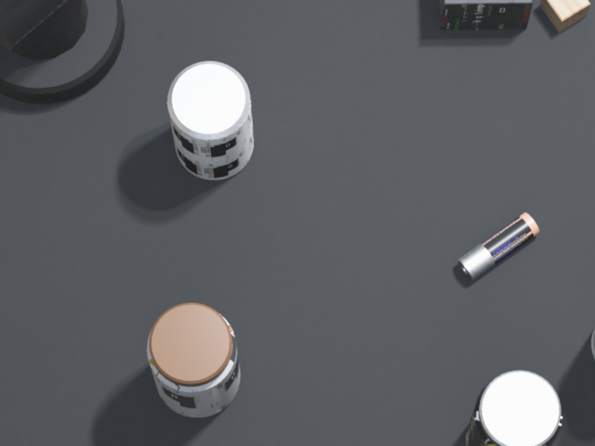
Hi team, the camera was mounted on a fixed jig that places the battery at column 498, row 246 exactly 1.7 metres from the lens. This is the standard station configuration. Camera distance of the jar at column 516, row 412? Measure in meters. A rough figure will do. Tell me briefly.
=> The depth is 1.6 metres.
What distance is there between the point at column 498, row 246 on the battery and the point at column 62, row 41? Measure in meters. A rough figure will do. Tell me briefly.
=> Straight line: 0.3 metres.
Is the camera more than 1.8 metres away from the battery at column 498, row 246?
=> No
